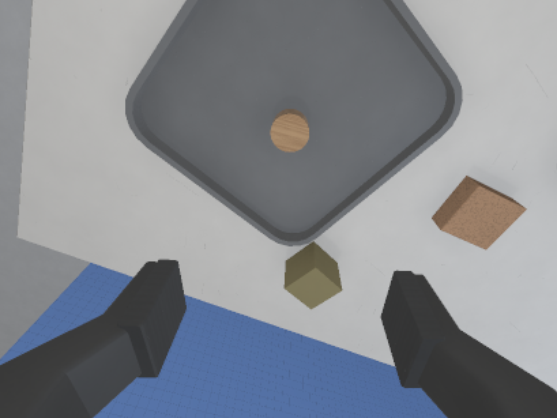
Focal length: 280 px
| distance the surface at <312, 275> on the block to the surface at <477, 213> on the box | 232 millimetres |
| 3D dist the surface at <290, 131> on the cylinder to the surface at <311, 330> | 390 millimetres |
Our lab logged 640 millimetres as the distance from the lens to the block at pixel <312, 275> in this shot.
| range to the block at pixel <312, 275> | 640 millimetres |
